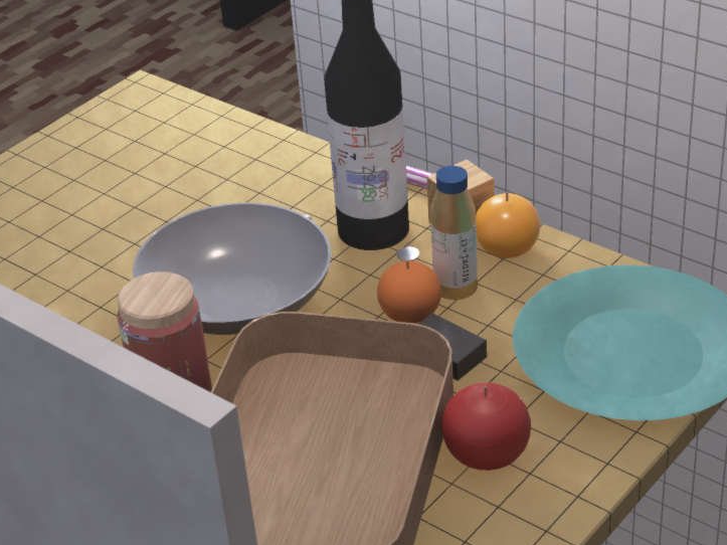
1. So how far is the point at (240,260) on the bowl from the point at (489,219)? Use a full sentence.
Taking depth into account, the point at (240,260) on the bowl and the point at (489,219) are 0.26 metres apart.
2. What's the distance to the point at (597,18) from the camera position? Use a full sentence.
The range from the camera to the point at (597,18) is 1.84 metres.
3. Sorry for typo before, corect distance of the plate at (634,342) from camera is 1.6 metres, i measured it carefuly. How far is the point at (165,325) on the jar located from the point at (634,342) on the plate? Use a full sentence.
As the crow flies, the point at (165,325) on the jar to the point at (634,342) on the plate is 0.48 metres.
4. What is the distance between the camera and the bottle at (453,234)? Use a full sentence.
The z-distance from the camera to the bottle at (453,234) is 1.63 metres.
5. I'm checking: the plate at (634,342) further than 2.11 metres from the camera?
No
